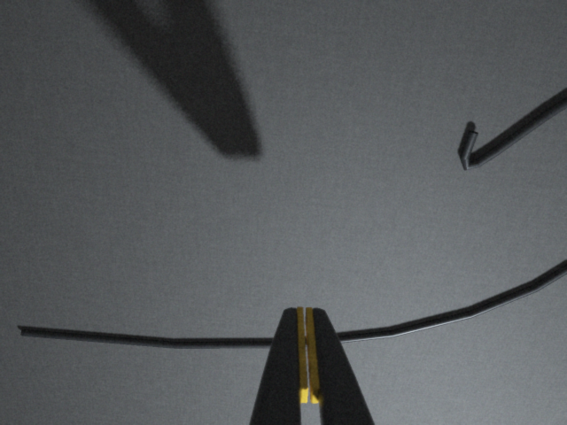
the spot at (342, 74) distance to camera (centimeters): 16
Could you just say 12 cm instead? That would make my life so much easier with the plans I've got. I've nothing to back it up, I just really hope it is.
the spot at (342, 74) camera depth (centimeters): 16
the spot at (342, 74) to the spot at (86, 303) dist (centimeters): 18.7
